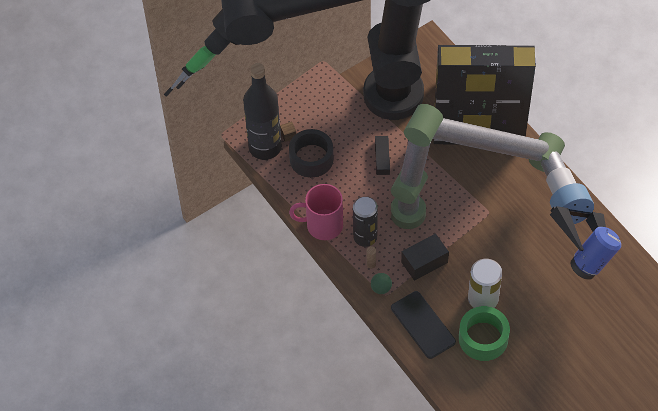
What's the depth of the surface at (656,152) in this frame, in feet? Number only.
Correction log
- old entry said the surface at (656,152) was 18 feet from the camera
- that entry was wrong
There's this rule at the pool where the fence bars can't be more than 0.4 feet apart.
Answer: 15.3
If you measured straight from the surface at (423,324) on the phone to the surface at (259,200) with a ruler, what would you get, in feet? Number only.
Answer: 3.7
